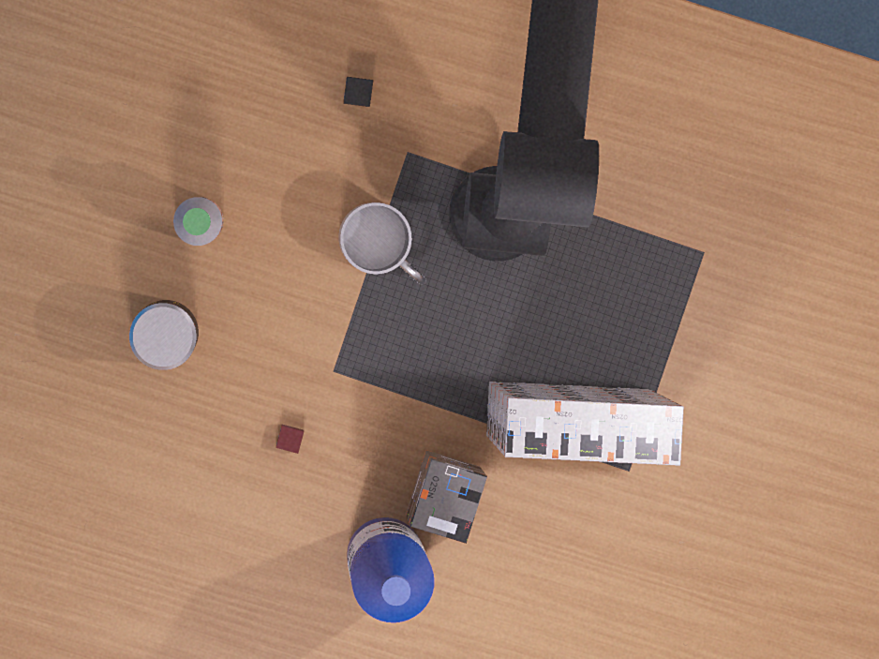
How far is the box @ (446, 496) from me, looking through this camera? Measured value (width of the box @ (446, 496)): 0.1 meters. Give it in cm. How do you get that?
Real span ≈ 10.0 cm (given)
Opposite edges: (414, 486), (477, 506)
Span in the image = √((477 − 414)² + (506 − 486)²) = 66 px
Focal length ≈ 3010 px
Depth = focal length × real span ÷ span in the image = 3010 × 10.0 ÷ 66 = 456.1 cm
